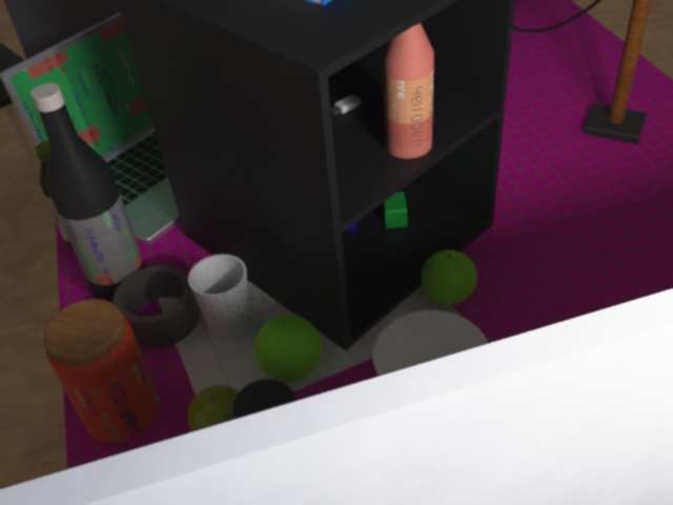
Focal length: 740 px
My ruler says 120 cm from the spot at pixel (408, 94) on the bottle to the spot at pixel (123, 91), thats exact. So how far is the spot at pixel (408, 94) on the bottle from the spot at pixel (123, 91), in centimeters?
120 cm

